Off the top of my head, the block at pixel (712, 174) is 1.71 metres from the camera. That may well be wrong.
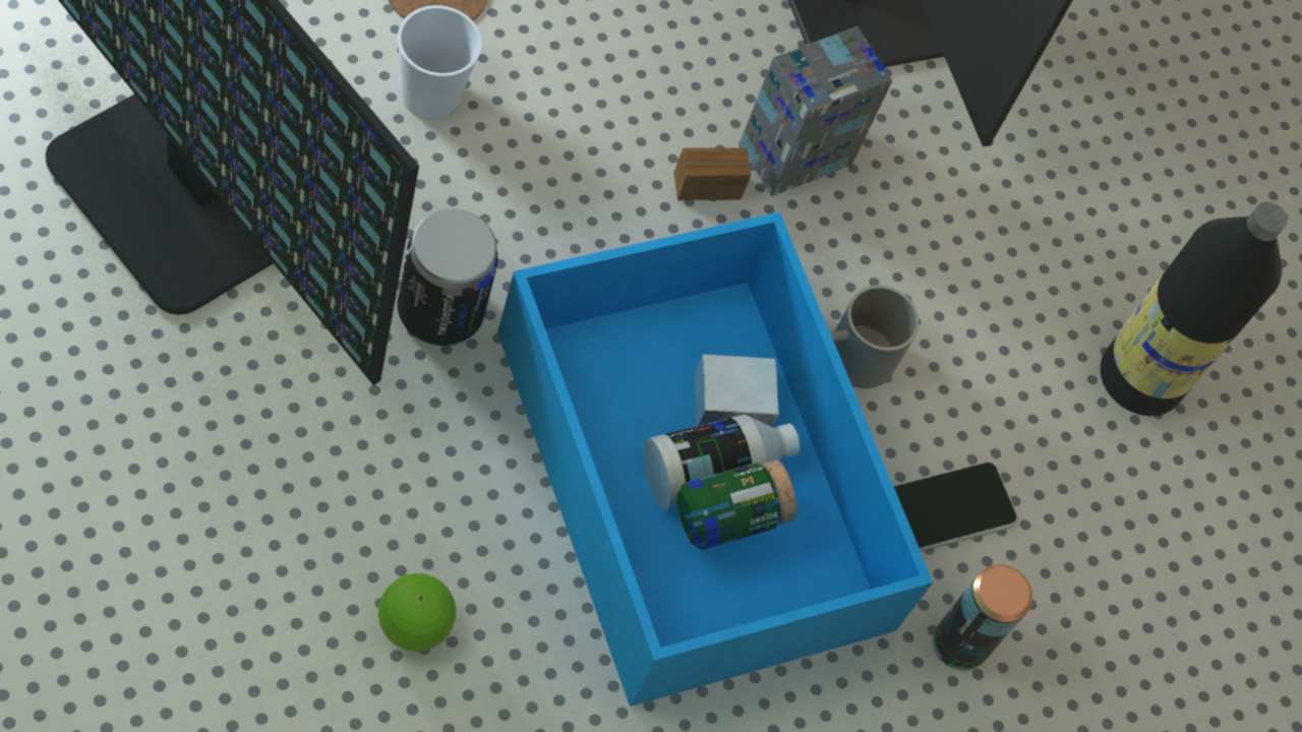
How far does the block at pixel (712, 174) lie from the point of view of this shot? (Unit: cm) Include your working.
True span ≈ 7.4 cm
Opposite edges: (673, 173), (750, 173)
Span in the image = 750 − 673 = 77 px
Focal length ≈ 2420 px
Distance from the camera = focal length × true span ÷ span in the image = 2420 × 7.4 ÷ 77 = 232.6 cm
